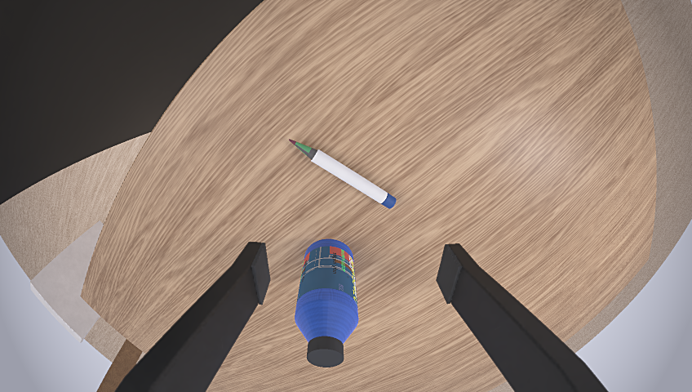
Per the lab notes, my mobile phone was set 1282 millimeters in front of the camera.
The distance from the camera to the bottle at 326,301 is 212 millimeters.
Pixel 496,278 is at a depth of 341 millimeters.
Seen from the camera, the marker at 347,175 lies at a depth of 257 millimeters.
